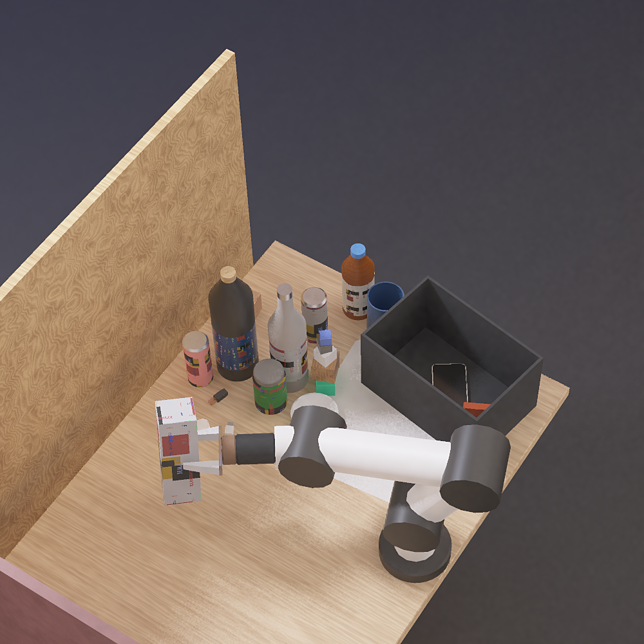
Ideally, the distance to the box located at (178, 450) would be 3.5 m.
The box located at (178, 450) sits 3.06 m from the camera.
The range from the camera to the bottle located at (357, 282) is 3.43 m.
